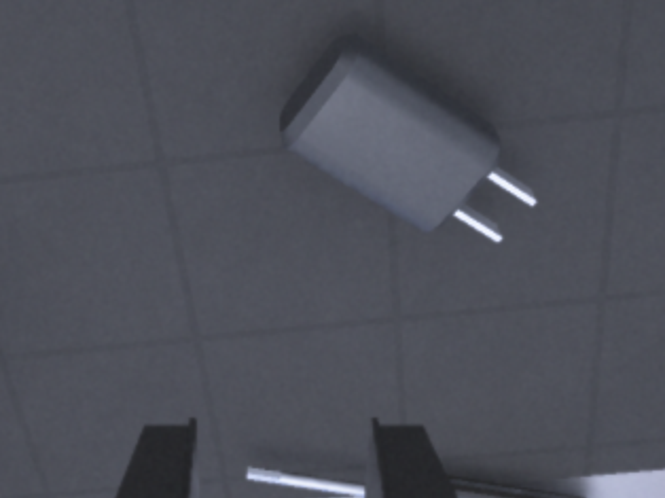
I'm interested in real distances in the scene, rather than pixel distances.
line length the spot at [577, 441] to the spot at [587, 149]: 10.2 centimetres
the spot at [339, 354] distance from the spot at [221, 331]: 3.5 centimetres
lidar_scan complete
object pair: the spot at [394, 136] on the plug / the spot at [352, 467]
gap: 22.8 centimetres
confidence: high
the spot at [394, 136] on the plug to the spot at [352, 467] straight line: 22.8 centimetres
